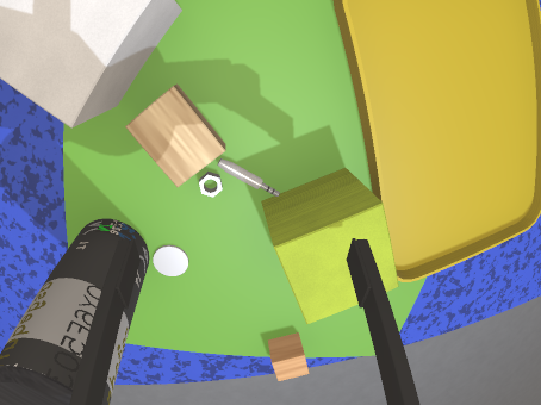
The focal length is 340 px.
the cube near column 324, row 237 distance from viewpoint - 0.166 metres
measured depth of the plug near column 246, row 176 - 0.202 metres
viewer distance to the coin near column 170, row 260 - 0.224 metres
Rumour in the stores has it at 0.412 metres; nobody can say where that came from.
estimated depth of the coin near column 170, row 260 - 0.224 metres
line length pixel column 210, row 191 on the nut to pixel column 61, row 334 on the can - 0.121 metres
